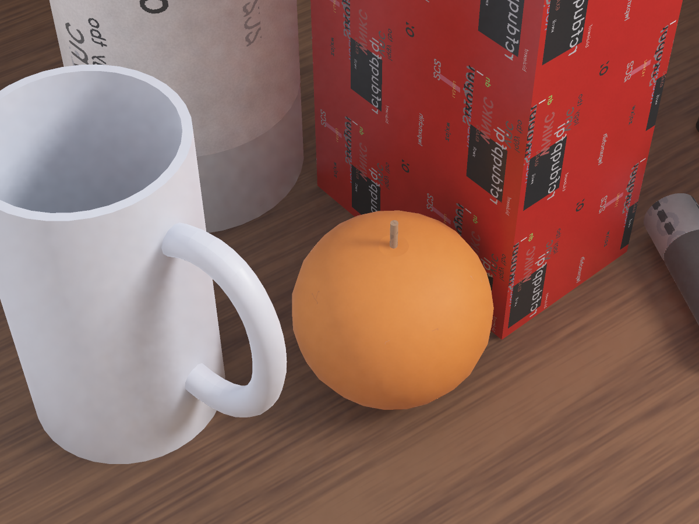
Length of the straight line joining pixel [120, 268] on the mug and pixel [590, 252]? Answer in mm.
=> 185 mm
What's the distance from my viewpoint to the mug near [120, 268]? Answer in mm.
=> 354 mm
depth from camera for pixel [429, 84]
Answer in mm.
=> 410 mm
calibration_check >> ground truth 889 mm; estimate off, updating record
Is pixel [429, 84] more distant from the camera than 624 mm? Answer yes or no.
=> yes
